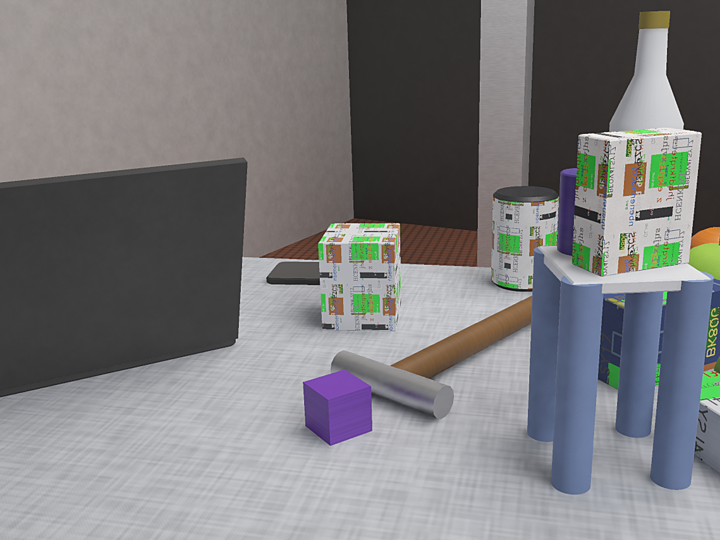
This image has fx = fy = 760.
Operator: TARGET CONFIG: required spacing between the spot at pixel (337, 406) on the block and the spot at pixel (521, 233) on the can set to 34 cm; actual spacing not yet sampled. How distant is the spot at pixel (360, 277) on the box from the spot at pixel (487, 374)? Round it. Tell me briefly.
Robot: My estimate is 16 cm.
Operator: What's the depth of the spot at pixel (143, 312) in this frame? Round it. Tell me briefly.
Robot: The spot at pixel (143, 312) sits about 67 cm away.
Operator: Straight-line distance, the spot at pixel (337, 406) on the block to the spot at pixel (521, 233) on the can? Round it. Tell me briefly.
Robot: Roughly 38 cm.
